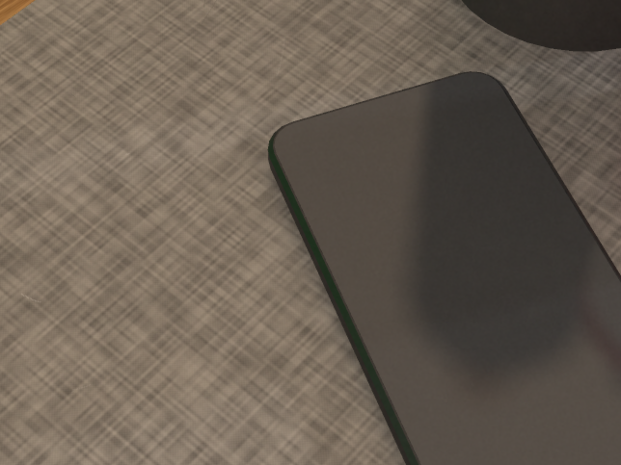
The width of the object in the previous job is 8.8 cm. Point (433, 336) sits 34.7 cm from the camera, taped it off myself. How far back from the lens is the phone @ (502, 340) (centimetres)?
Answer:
34.6 cm
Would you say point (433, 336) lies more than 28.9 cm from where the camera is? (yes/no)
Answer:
yes
